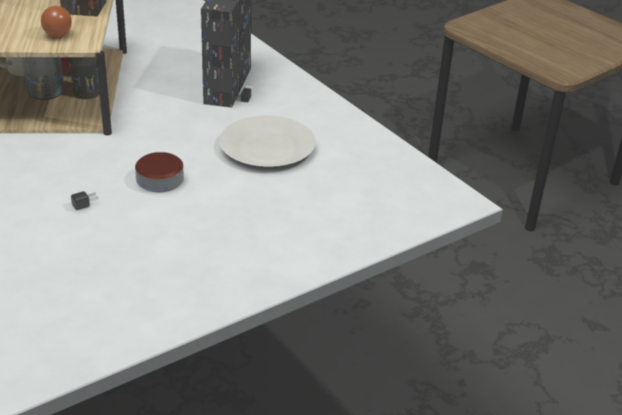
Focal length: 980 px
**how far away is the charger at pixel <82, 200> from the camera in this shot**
5 feet.

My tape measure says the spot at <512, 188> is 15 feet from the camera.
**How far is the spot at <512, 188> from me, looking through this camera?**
15 feet.

